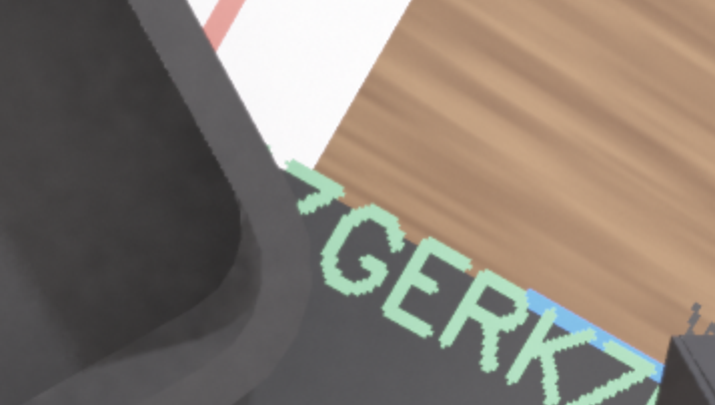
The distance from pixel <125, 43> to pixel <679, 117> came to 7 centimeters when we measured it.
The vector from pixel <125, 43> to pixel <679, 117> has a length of 7 centimeters.
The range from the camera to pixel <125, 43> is 12 centimeters.
